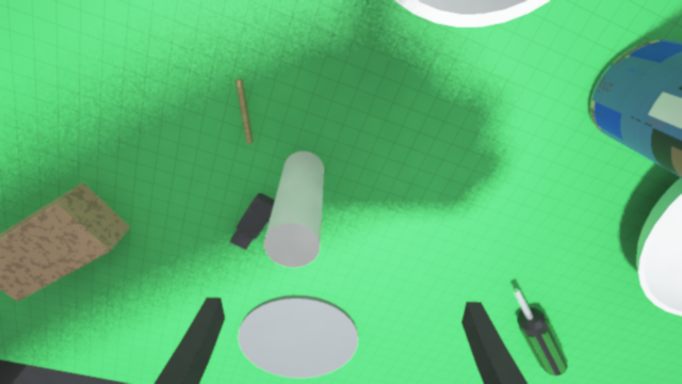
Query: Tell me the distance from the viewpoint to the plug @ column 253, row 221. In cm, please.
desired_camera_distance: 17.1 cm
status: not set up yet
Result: 22.7 cm.
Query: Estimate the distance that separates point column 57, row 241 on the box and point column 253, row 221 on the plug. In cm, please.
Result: They're about 11.2 cm apart.
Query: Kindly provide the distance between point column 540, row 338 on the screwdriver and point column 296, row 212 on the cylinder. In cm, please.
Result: Roughly 22.7 cm in a straight line.
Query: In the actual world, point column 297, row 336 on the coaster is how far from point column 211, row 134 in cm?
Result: About 17.3 cm apart.
